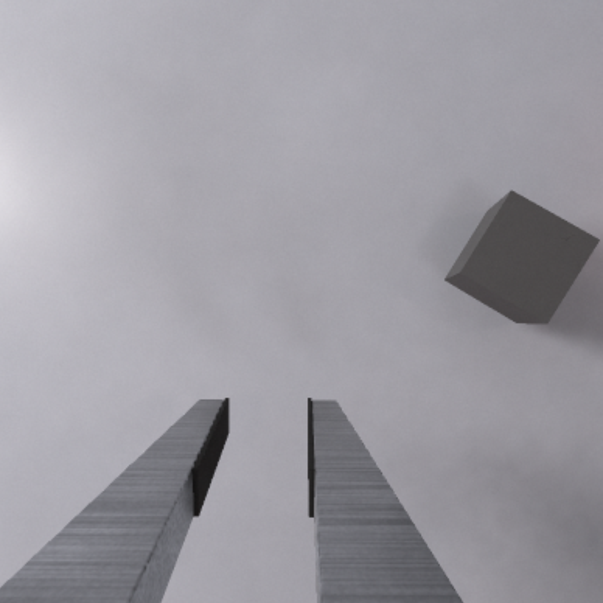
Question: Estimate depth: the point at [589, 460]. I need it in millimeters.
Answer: 169

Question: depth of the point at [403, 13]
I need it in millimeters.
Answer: 182

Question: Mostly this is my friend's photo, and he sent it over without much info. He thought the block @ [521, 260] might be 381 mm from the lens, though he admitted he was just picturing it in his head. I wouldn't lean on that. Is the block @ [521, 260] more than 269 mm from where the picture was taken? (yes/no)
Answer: no

